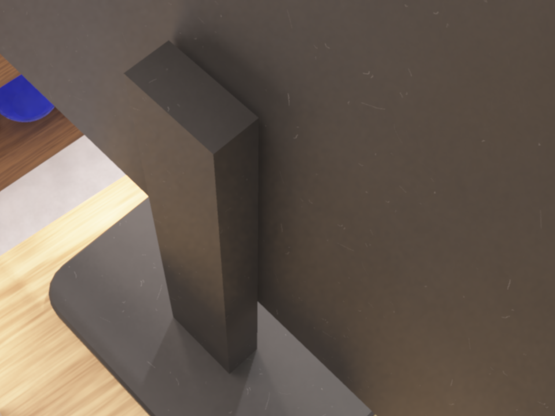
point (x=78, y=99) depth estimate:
56.4 centimetres
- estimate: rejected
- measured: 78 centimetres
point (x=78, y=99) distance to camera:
78 centimetres
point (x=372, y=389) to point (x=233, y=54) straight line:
29.9 centimetres
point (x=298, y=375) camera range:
84.2 centimetres
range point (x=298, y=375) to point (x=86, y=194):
155.7 centimetres
